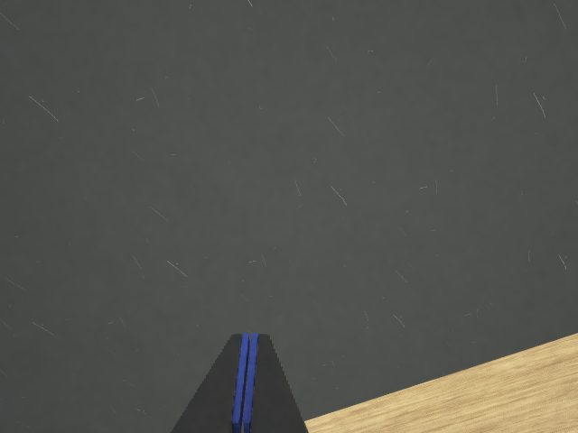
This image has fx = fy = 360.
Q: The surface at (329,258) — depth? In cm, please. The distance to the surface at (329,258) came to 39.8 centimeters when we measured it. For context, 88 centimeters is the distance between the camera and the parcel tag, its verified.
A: 39.8
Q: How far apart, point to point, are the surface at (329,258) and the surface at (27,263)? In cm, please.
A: 33.1
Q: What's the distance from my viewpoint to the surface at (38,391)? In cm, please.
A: 49.4
